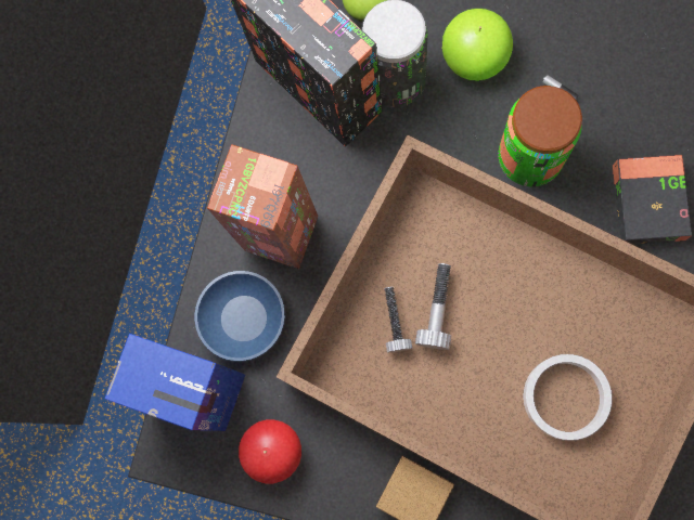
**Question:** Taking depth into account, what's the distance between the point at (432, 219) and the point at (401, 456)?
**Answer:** 0.272 metres

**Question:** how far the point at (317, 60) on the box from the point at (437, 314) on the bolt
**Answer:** 0.31 metres

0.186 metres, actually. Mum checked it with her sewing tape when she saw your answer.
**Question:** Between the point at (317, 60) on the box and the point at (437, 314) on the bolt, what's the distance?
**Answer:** 0.186 metres

